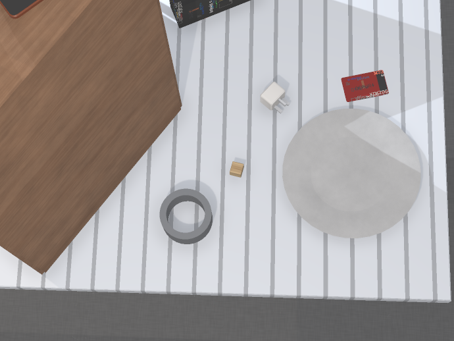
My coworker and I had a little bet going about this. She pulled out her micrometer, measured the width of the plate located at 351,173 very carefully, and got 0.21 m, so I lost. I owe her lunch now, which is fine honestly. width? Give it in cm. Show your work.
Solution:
True size = 21.0 cm (given)
So the width is 21.0 cm.
